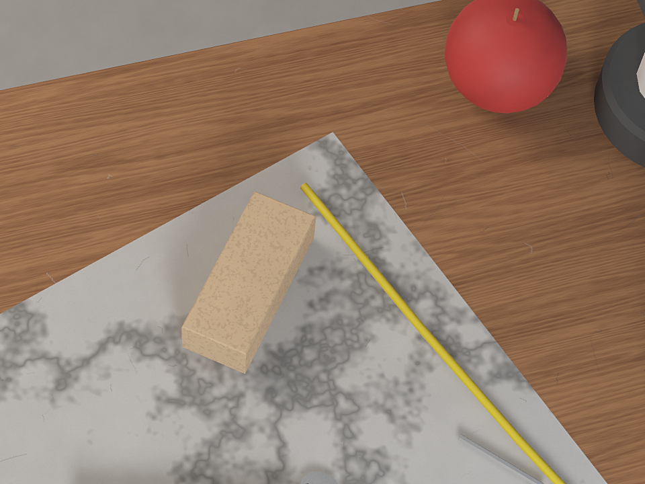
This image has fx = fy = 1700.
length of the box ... 4 inches.
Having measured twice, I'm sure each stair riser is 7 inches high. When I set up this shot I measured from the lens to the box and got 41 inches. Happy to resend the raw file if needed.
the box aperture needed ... 2 inches.
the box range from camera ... 41 inches.
